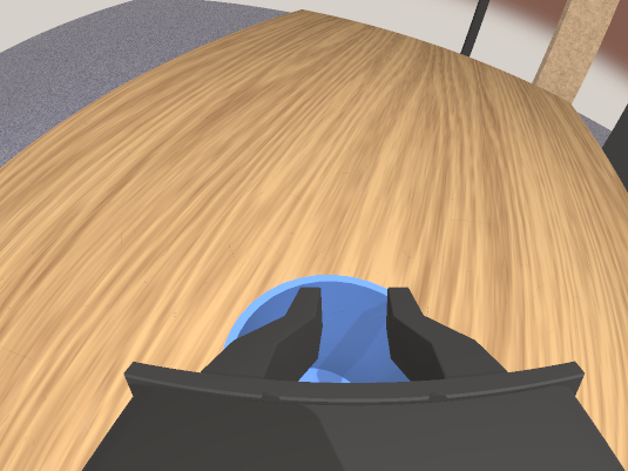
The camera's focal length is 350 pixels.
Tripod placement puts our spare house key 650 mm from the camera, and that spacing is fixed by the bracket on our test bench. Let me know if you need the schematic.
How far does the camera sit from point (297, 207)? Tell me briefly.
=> The distance between the lens and point (297, 207) is 291 mm.
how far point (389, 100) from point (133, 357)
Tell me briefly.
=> The Euclidean distance from point (389, 100) to point (133, 357) measures 447 mm.
